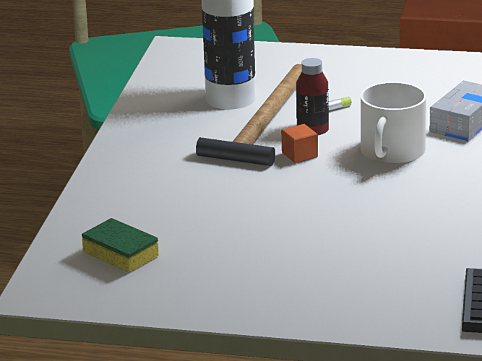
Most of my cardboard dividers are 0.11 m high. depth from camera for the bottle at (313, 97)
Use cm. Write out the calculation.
Actual span ≈ 10.4 cm
Opposite edges: (312, 58), (312, 129)
Span in the image = 129 - 58 = 71 px
Focal length ≈ 1860 px
Depth = focal length * actual span / span in the image = 1860 * 10.4 / 71 = 272.5 cm
